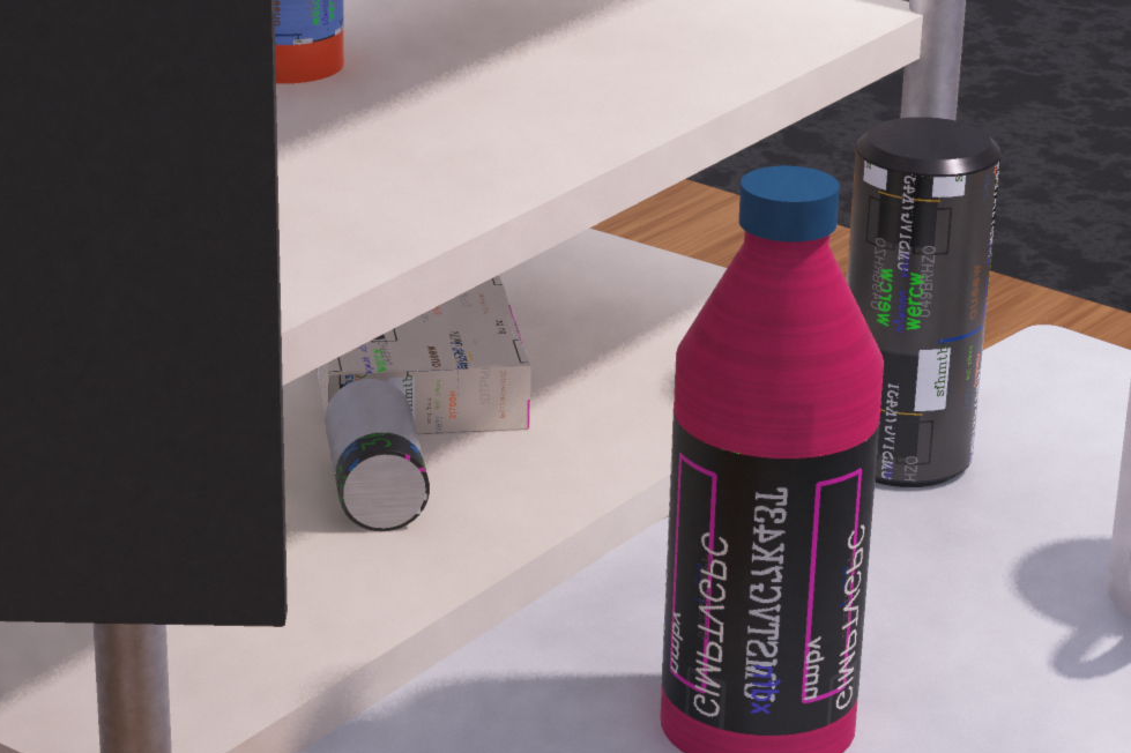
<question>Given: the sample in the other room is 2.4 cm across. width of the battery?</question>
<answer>3.2 cm</answer>
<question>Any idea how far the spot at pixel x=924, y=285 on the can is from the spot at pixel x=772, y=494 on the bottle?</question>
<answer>21.6 cm</answer>
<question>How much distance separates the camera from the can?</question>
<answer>113.8 cm</answer>
